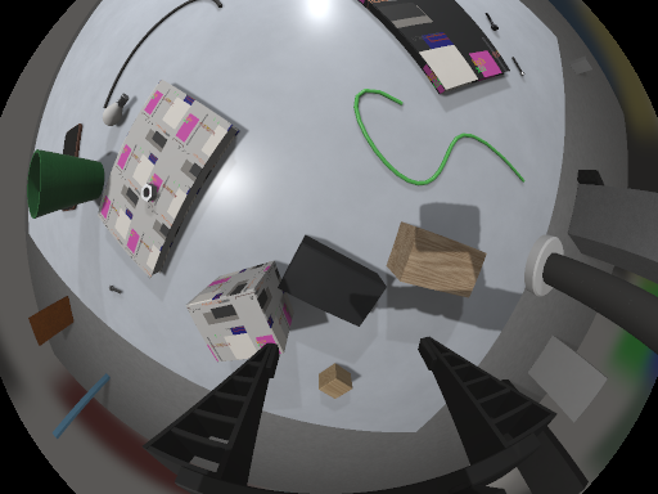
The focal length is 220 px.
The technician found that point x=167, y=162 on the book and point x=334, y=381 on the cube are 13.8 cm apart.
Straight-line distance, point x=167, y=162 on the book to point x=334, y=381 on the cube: 13.8 cm.
